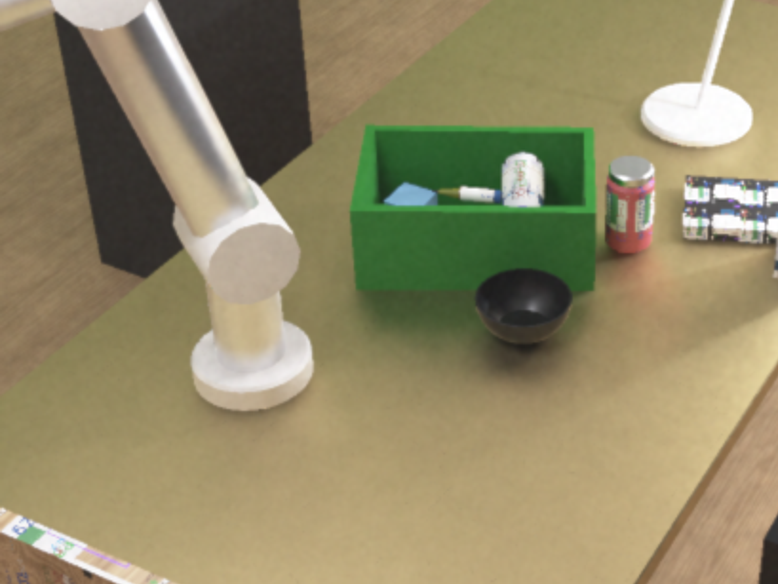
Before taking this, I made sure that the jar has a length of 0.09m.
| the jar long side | 0.09m |
